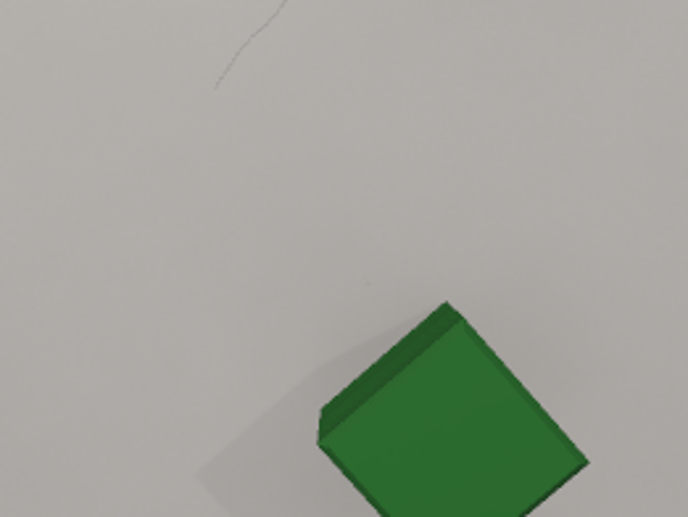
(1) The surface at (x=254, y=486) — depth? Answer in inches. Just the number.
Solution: 6.5
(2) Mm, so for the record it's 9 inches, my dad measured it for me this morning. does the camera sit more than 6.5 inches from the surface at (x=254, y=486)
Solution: yep
